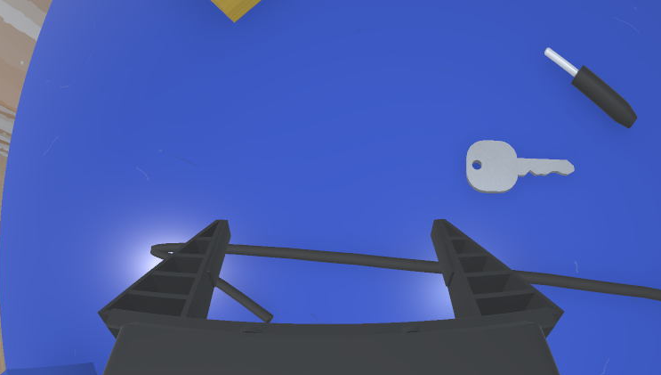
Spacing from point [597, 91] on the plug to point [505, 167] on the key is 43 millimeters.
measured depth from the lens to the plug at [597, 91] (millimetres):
92
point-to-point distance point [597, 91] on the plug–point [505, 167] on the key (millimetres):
43
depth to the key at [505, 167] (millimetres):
101
